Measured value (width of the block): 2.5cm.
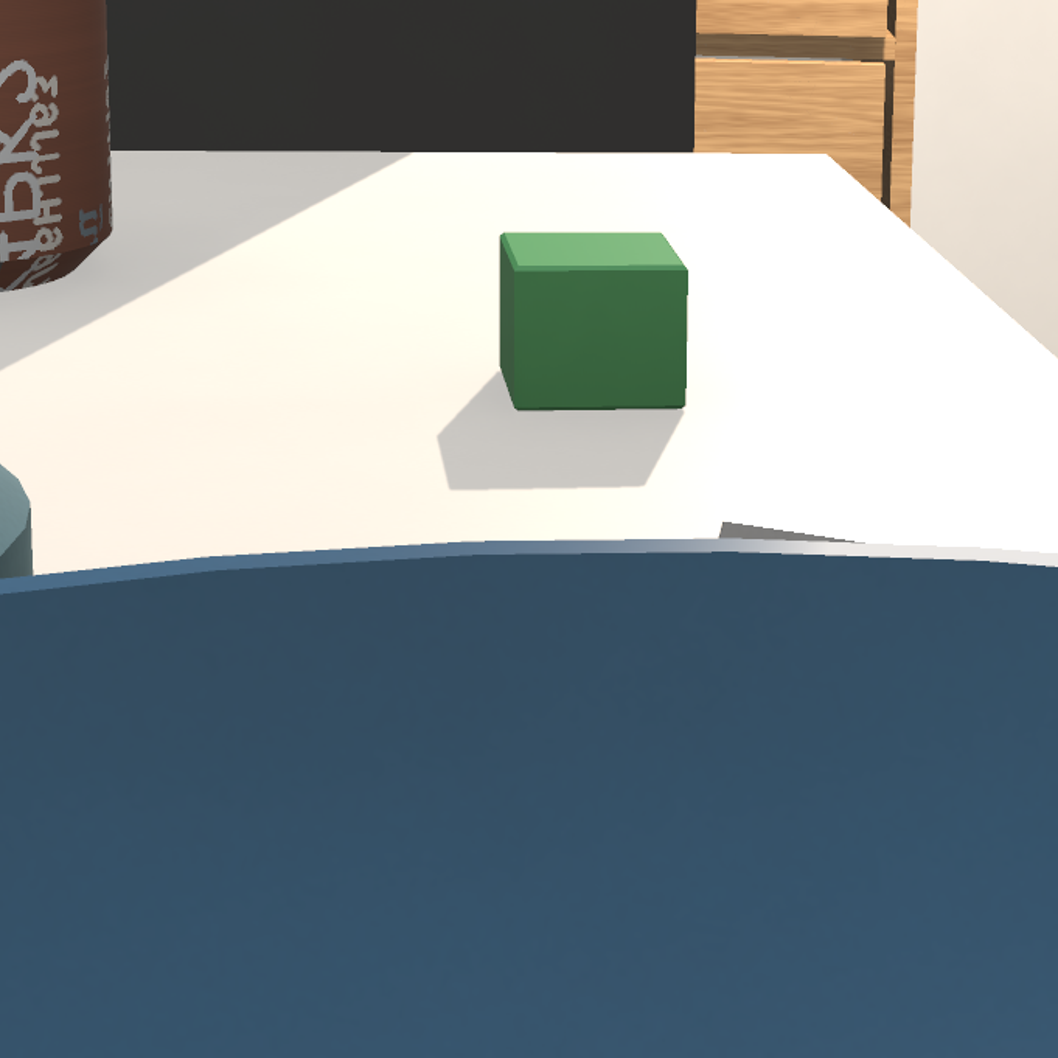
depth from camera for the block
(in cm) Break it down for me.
Actual size ≈ 2.5 cm (as stated)
Edges: (499, 321), (685, 321)
Apparent size = 685 - 499 = 186 px
Focal length ≈ 3120 px
Distance = focal length · actual size / apparent size = 3120 · 2.5 / 186 = 41.9 cm
